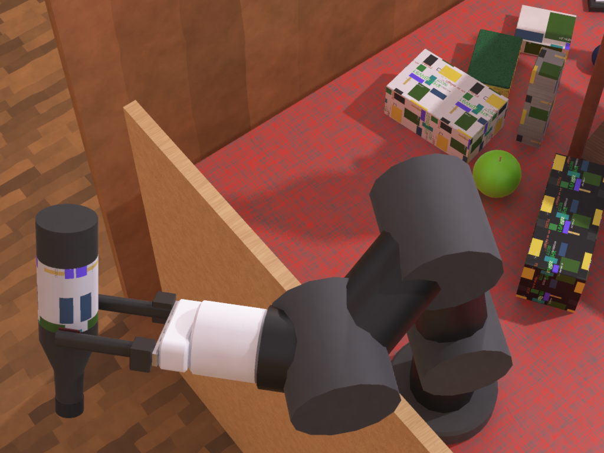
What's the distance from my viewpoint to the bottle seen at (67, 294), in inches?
45.9
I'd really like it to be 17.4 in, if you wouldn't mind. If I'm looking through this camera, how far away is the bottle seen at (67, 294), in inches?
45.9
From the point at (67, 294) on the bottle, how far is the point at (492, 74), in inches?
34.5
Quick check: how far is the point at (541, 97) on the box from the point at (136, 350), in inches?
31.1
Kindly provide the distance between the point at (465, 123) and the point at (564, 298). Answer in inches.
11.7
